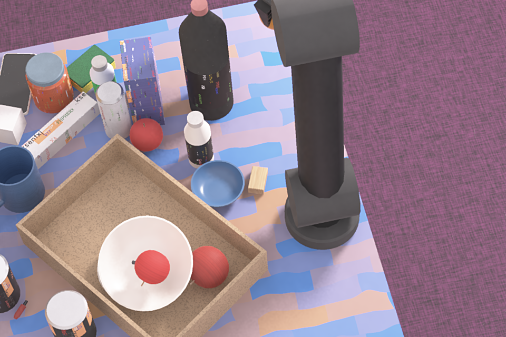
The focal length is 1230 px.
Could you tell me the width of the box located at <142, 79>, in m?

0.06 meters

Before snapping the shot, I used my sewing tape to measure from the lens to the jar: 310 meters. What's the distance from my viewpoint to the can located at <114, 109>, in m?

2.32 meters

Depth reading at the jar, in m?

Roughly 2.36 meters. The 310 meters figure must have the wrong number or unit.

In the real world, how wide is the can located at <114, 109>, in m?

0.05 meters

